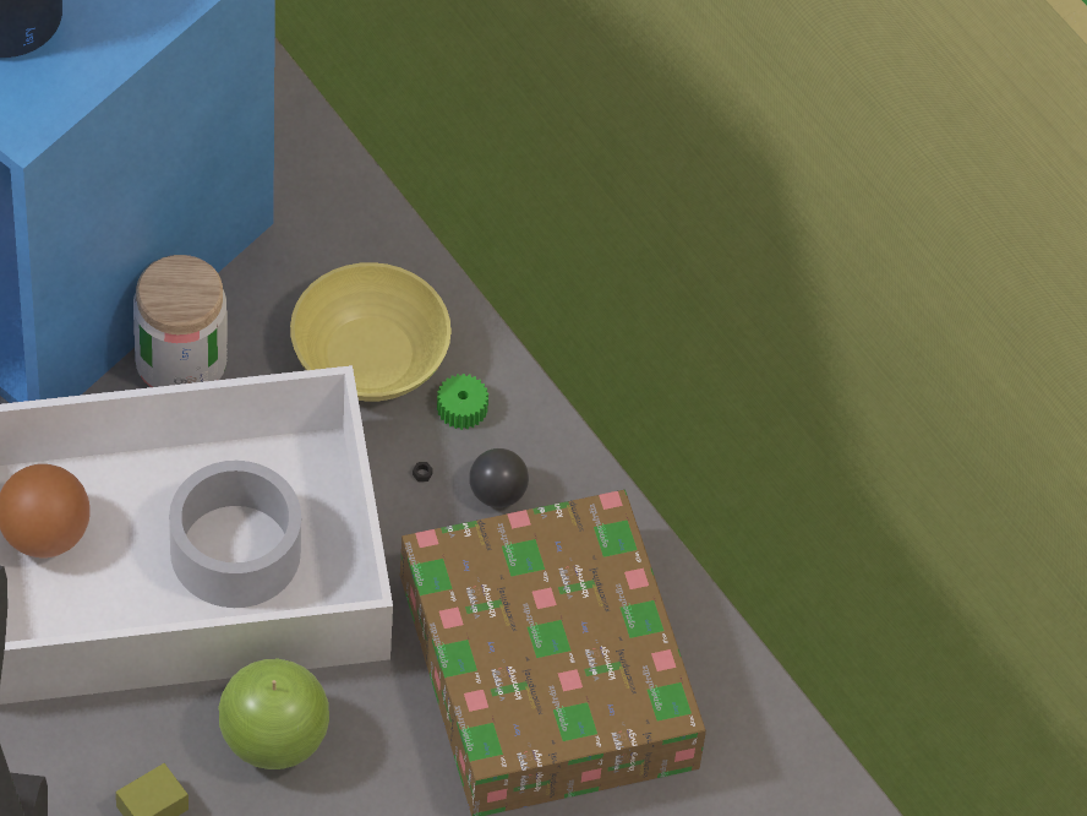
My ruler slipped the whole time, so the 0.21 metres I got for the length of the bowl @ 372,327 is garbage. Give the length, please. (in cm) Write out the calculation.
Distance: about 338.8 cm
Endpoints: (304, 291), (438, 365)
Size in pixels = sqrt((438 - 304)^2 + (365 - 291)^2) = 153 px
Focal length: about 4620 px
Physical size = distance * size in pixels / focal length = 338.8 * 153 / 4620 = 11.2 cm
